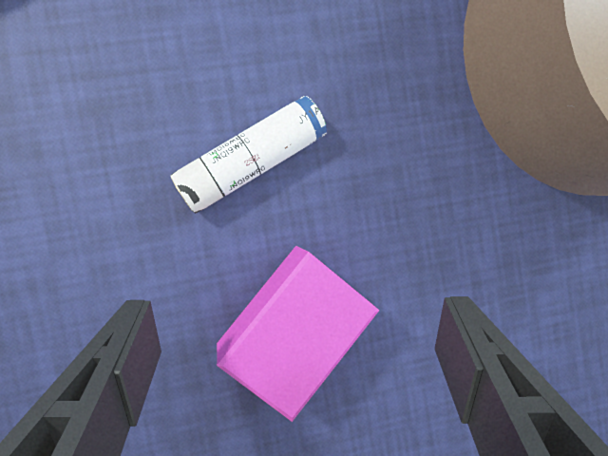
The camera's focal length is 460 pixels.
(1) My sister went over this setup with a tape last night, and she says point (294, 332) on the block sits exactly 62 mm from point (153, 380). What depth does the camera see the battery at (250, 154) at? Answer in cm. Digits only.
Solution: 16
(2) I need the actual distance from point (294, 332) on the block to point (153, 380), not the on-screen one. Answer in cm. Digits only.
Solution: 6.2
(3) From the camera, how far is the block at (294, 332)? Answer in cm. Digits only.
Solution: 15.3
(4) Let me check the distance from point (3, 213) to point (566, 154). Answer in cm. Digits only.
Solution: 20.4
